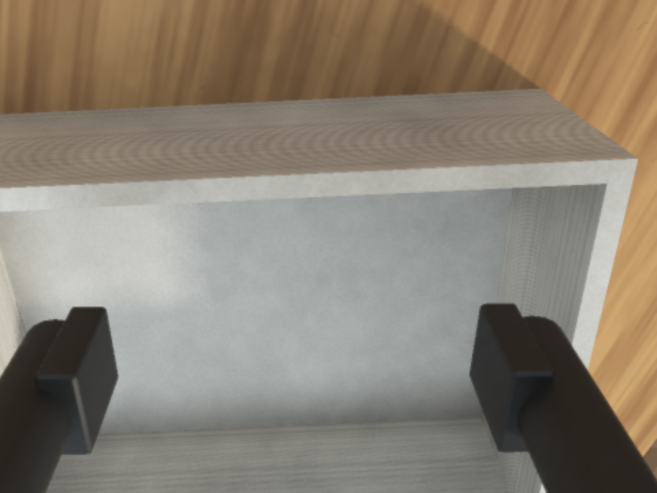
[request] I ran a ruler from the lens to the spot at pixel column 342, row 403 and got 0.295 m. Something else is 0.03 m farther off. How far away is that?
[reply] 0.325 m.
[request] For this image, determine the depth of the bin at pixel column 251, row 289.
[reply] 0.261 m.
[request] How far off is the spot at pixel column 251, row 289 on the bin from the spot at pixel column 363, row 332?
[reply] 0.053 m.
